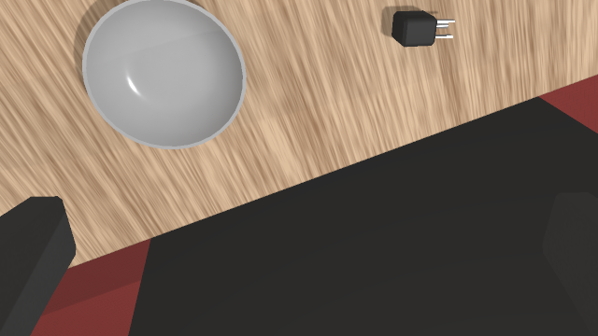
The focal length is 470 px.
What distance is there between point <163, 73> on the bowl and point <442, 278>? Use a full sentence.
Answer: The Euclidean distance from point <163, 73> on the bowl to point <442, 278> measures 57 cm.
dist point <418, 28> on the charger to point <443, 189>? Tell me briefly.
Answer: Point <418, 28> on the charger and point <443, 189> are 62 cm apart.
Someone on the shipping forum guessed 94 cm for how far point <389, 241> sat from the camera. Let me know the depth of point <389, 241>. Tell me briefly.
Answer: The distance from the camera to point <389, 241> is 88 cm.
